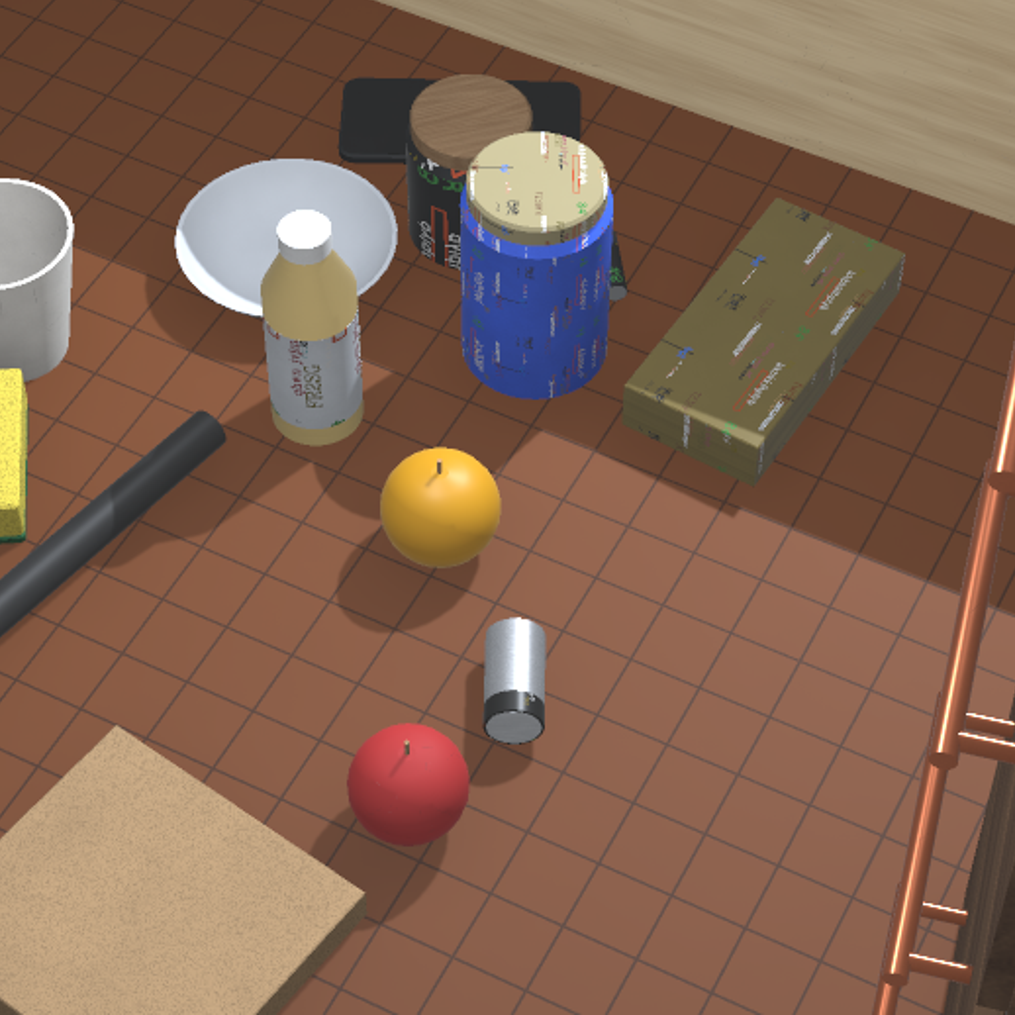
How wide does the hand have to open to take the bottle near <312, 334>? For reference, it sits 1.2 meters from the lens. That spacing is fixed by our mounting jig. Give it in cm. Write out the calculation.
Depth ~ 120.0 cm, as given
Edge pixels: (266, 331), (357, 323)
Size in pixels = sqrt((357 - 266)**2 + (331 - 323)**2) = 91 px
Focal length ~ 2770 px
Real size = depth * size in pixels / focal length = 120.0 * 91 / 2770 = 3.9 cm
